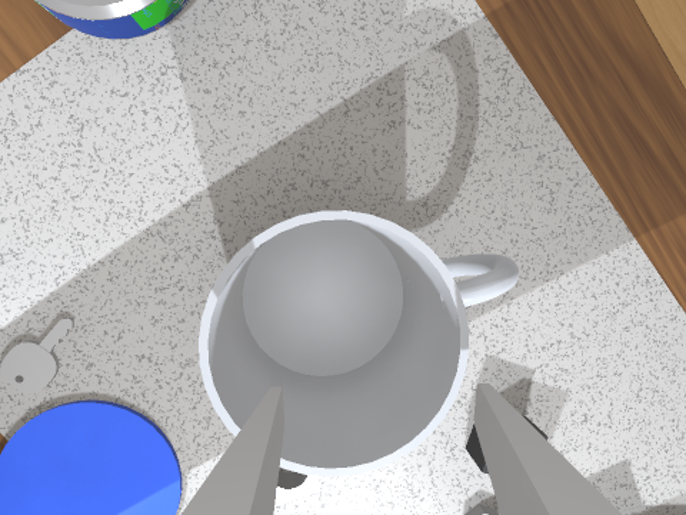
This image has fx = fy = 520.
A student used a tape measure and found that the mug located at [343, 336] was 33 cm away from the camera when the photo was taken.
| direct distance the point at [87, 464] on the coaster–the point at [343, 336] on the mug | 17.4 cm |
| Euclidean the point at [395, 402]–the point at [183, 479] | 16.5 cm |
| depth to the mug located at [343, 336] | 33 cm |
